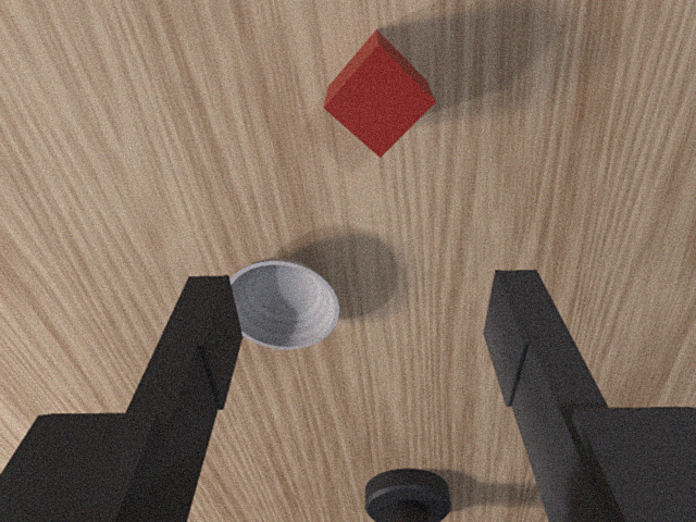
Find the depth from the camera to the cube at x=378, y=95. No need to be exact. 9 in
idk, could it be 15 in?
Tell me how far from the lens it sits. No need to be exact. 9 in
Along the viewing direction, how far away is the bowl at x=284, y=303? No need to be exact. 14 in
